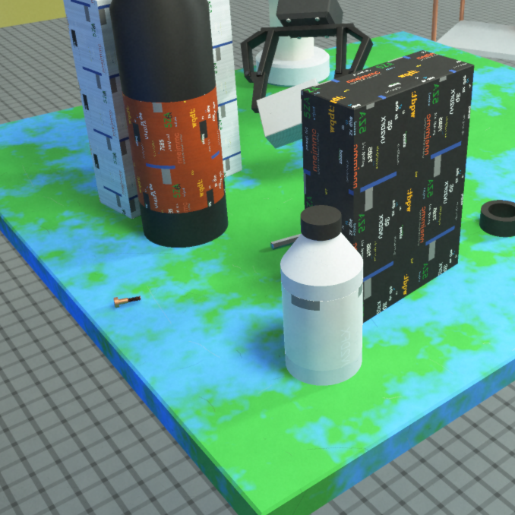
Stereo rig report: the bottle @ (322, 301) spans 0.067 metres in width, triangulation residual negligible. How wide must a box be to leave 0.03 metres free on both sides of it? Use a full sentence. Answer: That would be 0.127 metres.
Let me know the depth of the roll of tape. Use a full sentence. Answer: The scene depth at the roll of tape is 0.886 metres.
